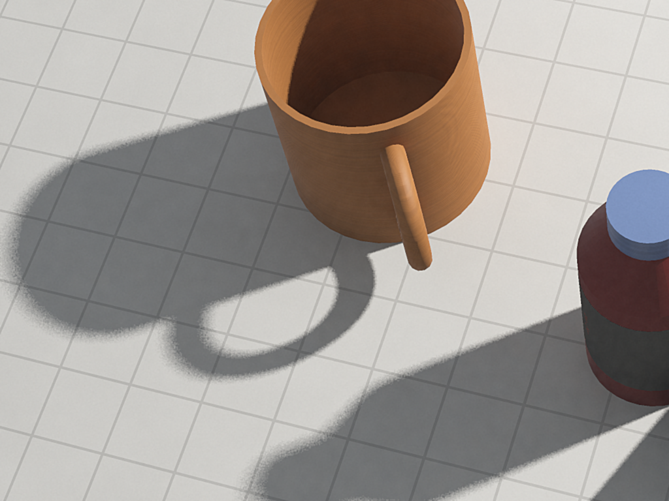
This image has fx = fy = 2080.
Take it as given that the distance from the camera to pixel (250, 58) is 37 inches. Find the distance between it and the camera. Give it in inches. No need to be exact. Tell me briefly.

The depth is 37 inches.

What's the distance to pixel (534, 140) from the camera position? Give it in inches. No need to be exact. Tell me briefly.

Depth: 35 inches.

